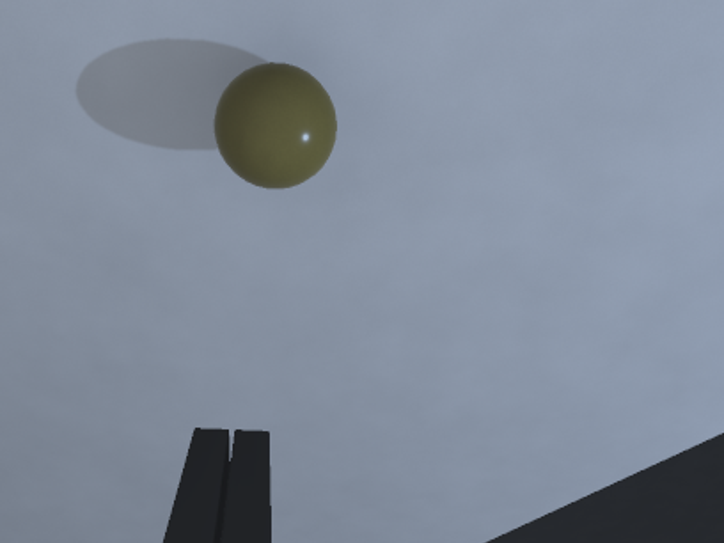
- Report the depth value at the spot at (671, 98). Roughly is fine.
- 24 cm
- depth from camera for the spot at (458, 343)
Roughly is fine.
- 31 cm
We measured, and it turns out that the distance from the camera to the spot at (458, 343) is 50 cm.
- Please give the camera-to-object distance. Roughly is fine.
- 50 cm
